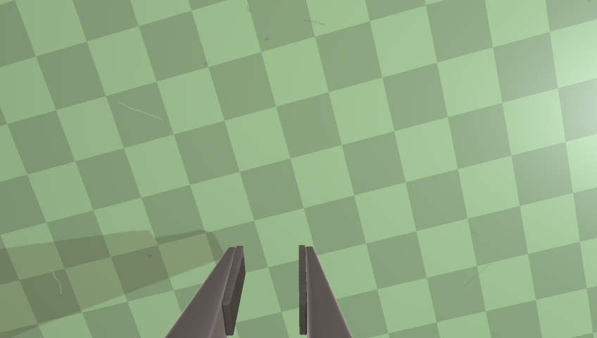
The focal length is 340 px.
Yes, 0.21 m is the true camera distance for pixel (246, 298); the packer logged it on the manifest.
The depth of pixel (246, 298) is 0.21 m.
